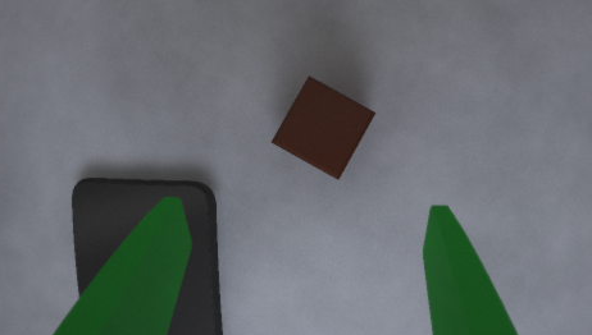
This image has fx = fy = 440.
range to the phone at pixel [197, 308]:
18.1 cm
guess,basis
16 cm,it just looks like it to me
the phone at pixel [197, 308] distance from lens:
18.1 cm
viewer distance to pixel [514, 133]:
17.7 cm
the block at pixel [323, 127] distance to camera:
15.6 cm
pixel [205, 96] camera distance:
18.6 cm
